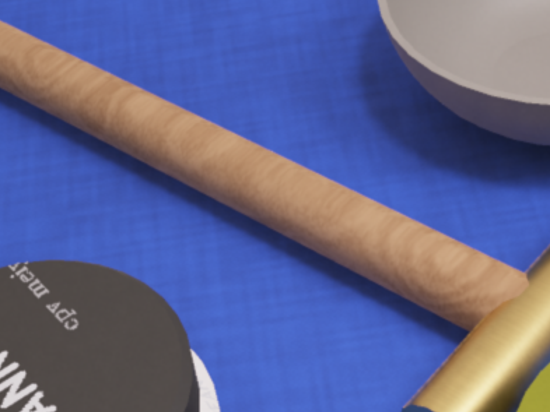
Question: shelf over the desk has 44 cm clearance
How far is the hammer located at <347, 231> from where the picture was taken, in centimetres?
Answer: Around 47 cm

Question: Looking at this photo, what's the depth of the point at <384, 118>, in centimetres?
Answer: Around 54.3 cm

